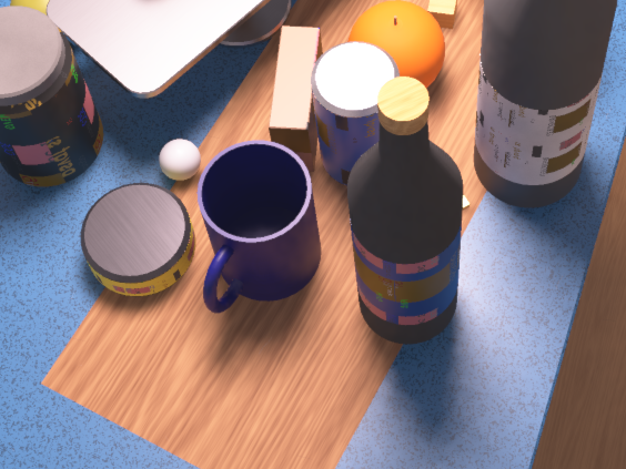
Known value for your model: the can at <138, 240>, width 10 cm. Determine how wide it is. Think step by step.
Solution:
True size ≈ 10.0 cm (from the question)
No estimate is needed, so the answer is 10.0 cm.
